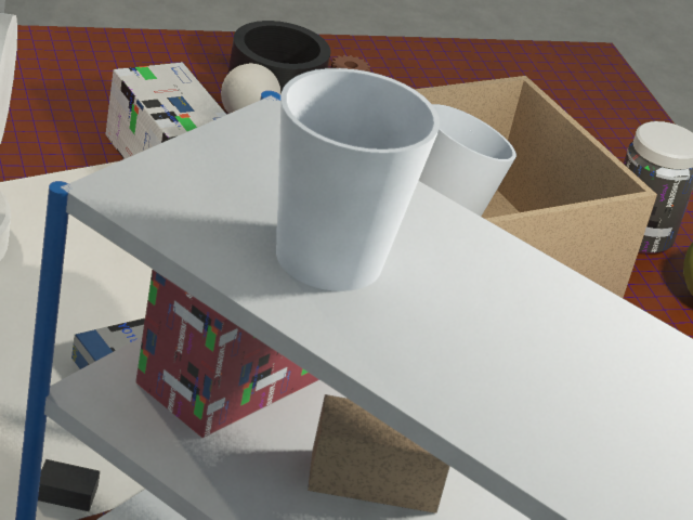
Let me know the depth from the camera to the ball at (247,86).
1660mm
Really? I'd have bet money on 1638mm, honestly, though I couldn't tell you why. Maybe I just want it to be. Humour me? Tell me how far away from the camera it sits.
1660mm
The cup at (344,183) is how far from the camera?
906mm
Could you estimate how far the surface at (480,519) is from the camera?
1050mm
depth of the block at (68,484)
1223mm
